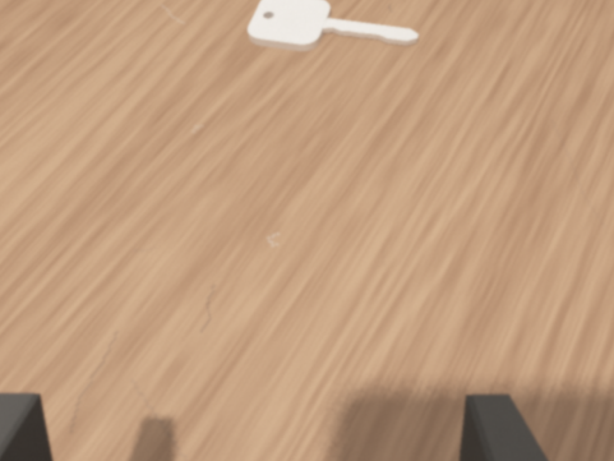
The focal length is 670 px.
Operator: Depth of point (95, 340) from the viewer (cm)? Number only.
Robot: 16.4
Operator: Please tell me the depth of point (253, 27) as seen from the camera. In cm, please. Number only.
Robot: 22.5
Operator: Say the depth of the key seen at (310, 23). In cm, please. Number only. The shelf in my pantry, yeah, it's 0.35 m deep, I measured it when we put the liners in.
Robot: 22.4
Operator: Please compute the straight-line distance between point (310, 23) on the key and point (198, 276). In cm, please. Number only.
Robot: 10
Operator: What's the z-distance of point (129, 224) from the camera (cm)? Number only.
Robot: 18.4
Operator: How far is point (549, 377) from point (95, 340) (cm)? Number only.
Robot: 10.7
